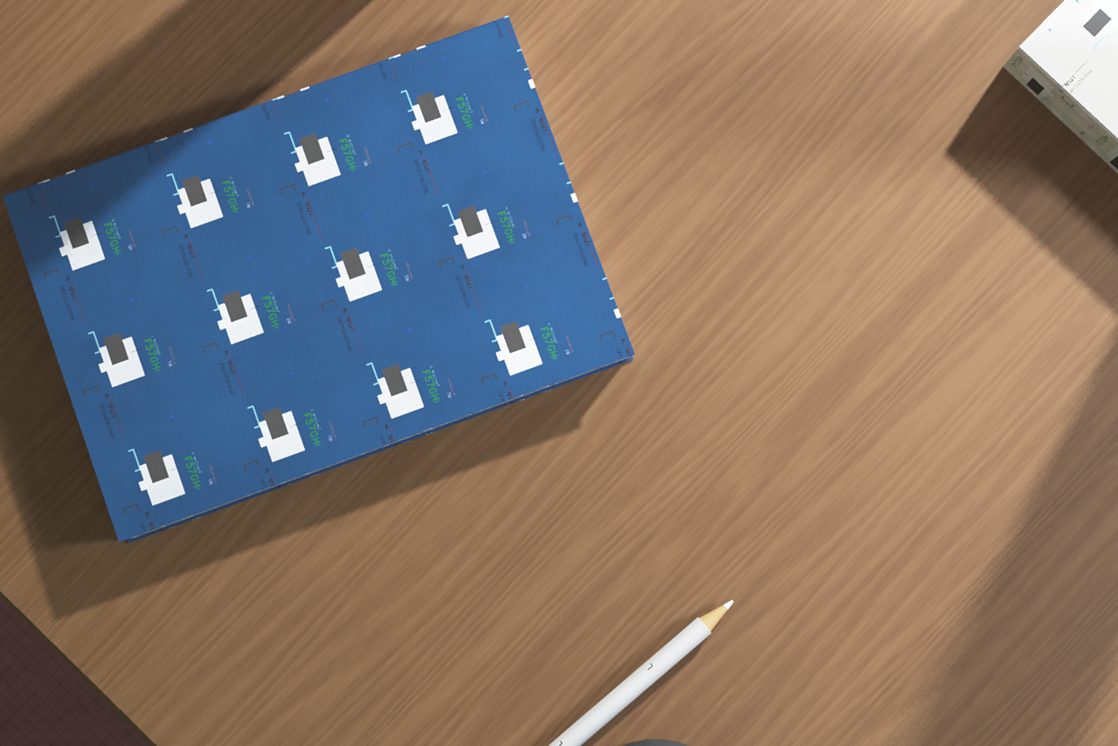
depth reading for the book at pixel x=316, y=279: 81 cm.
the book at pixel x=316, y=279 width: 17 cm.
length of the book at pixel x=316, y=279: 24 cm.
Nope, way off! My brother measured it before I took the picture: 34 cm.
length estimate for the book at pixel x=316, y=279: 34 cm.
